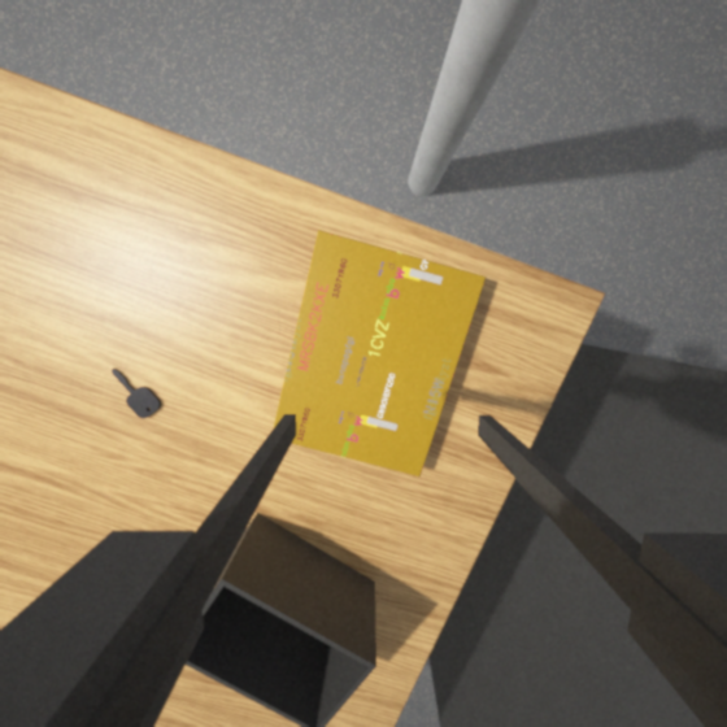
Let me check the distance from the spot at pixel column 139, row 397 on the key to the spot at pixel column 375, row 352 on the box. 21.3 centimetres.
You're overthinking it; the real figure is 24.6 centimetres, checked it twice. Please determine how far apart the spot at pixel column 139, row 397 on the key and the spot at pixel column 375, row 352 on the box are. 24.6 centimetres.
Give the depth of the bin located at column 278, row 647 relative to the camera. 33.7 centimetres.
